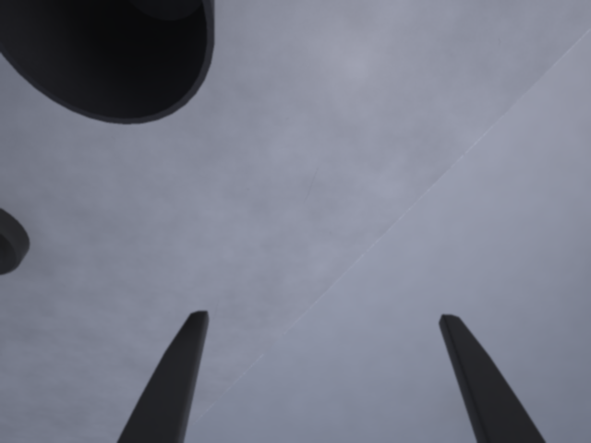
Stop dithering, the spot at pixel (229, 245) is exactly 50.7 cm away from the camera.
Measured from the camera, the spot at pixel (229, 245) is 50.7 cm away.
